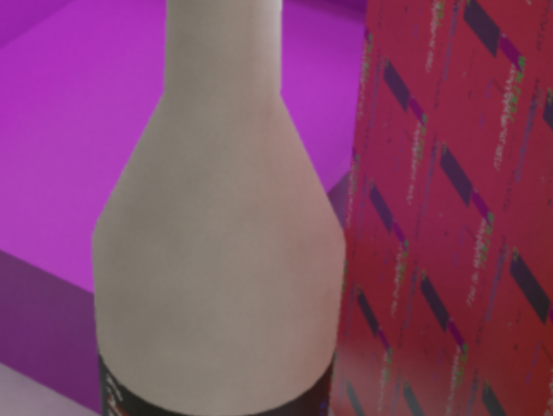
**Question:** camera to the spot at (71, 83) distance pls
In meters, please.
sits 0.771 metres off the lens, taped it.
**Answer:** 0.771 metres.

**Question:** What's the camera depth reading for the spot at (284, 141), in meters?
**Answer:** 0.337 metres.

